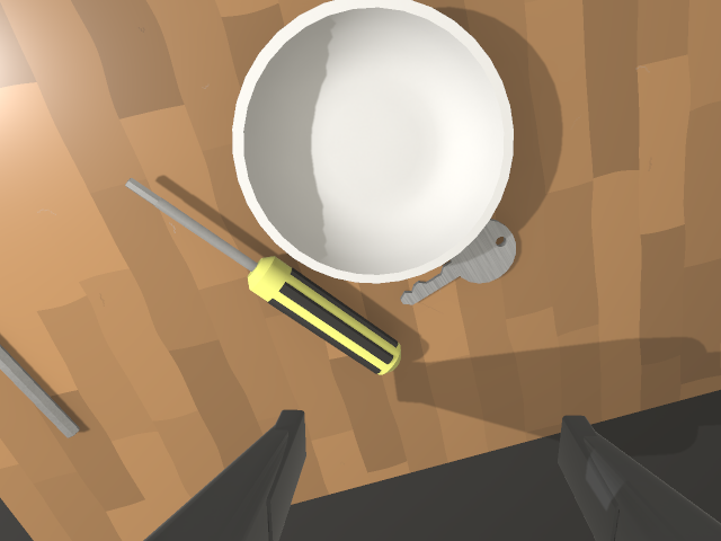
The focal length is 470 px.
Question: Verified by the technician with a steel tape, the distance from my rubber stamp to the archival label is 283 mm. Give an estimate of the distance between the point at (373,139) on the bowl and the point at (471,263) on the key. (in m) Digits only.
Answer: 0.058

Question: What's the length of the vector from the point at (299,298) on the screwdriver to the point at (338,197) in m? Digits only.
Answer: 0.036

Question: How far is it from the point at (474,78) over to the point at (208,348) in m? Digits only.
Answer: 0.133

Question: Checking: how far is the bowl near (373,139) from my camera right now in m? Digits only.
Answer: 0.154

